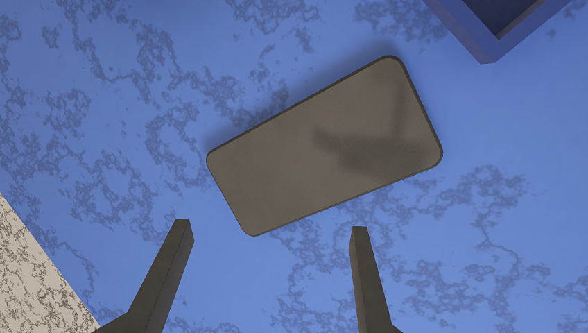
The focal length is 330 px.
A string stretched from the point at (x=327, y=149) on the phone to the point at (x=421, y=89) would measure 69 millimetres.
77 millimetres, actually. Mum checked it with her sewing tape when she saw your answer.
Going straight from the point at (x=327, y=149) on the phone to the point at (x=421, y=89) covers 77 millimetres.
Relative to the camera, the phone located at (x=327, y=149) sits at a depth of 245 millimetres.
